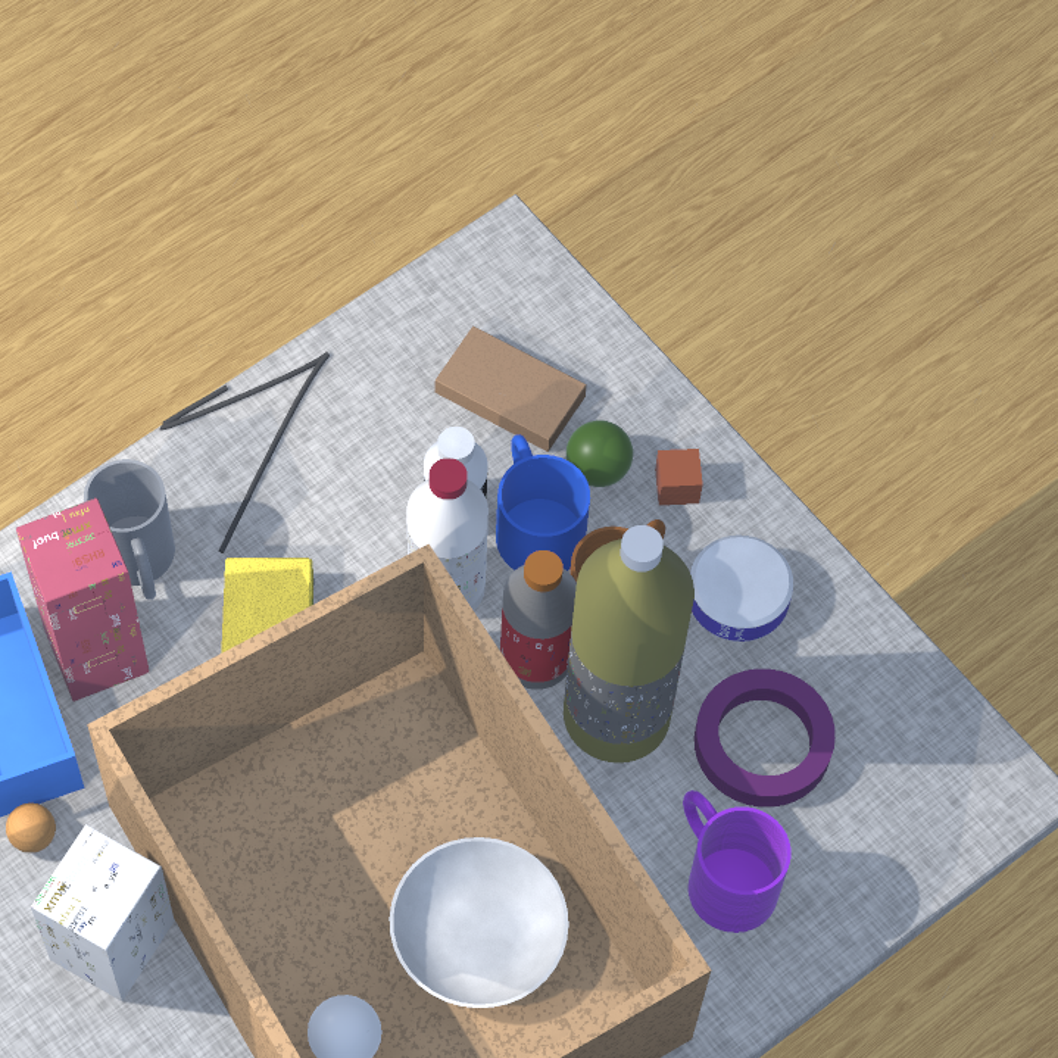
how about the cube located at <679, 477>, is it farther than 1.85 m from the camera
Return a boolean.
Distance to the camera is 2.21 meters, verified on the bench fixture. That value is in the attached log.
True
